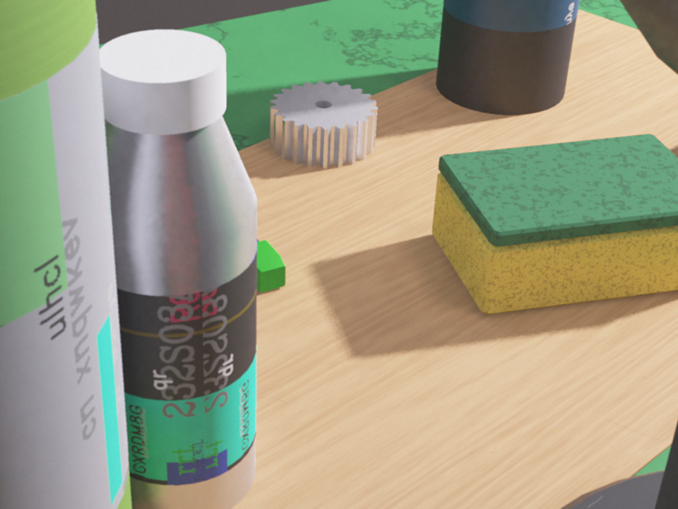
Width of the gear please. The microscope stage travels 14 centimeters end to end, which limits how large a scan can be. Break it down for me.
Depth: about 50.5 cm
Edges: (270, 124), (376, 124)
Size in the image = 376 - 270 = 106 px
Focal length: about 1210 px
Physical size = depth * size in the image / focal length = 50.5 * 106 / 1210 = 4.4 cm
